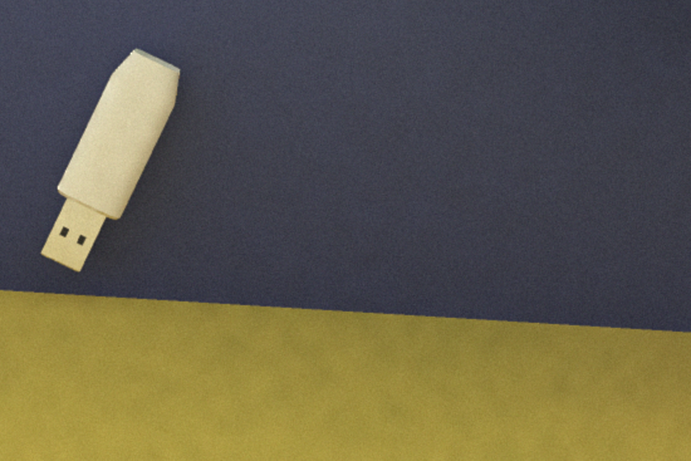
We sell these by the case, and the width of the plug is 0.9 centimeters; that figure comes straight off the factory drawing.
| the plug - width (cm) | 0.9 |
